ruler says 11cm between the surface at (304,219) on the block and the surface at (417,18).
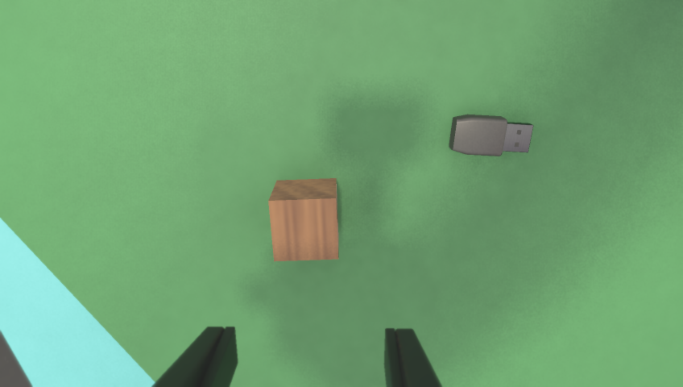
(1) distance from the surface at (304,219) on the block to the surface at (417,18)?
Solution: 11cm
